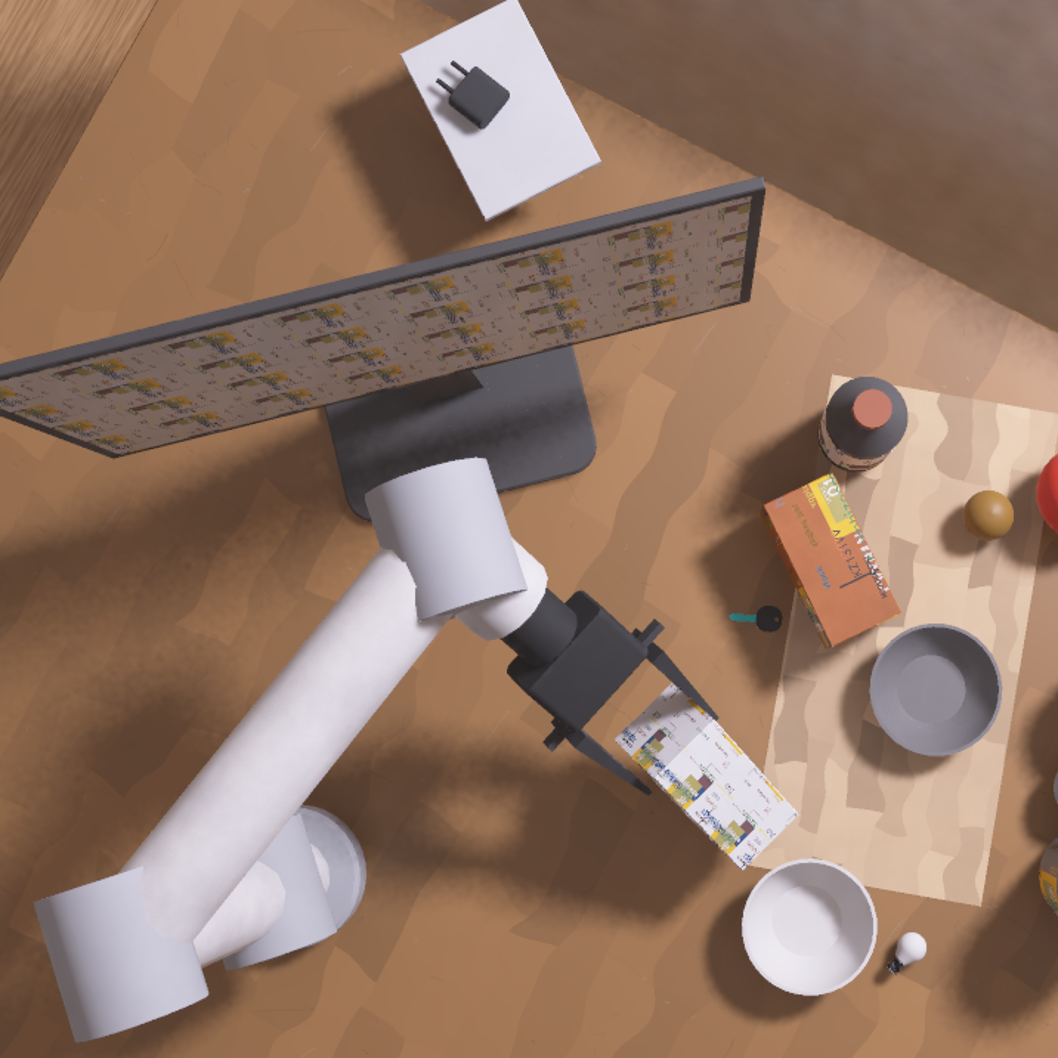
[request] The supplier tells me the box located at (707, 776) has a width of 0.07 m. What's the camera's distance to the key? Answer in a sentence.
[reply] The depth is 1.6 m.
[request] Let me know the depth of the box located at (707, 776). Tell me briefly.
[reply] Depth: 1.45 m.
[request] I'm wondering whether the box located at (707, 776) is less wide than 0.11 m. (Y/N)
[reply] Y
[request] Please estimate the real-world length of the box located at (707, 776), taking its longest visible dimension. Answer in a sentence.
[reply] It's 0.16 m long.
